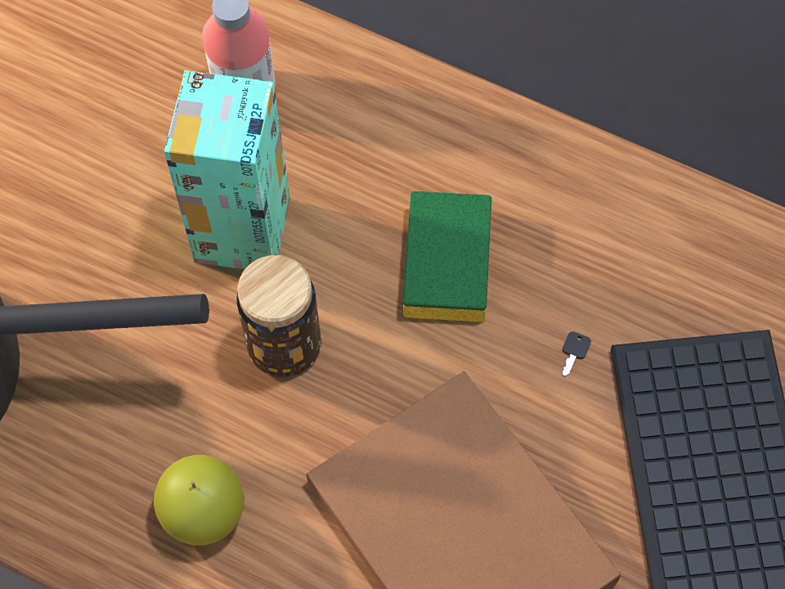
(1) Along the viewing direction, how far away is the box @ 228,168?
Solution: About 1.24 m.
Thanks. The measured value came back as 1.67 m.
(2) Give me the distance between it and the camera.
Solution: 1.67 m.
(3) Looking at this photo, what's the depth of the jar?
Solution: About 1.69 m.
